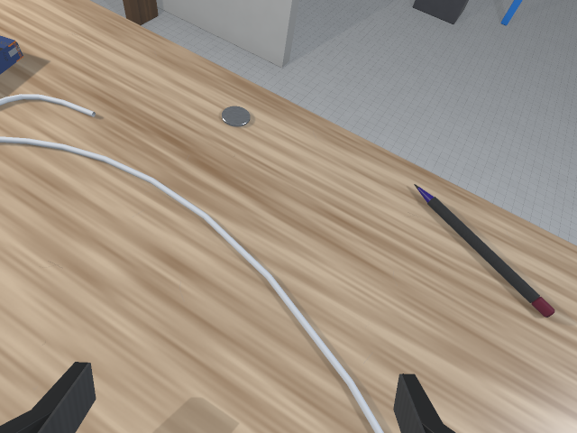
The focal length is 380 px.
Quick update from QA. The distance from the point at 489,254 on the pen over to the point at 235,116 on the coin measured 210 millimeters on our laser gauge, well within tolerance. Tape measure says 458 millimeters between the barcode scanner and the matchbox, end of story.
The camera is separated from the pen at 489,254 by 254 millimeters.
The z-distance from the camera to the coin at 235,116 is 302 millimeters.
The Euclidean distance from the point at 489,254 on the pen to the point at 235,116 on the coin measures 210 millimeters.
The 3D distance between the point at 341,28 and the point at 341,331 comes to 1926 millimeters.
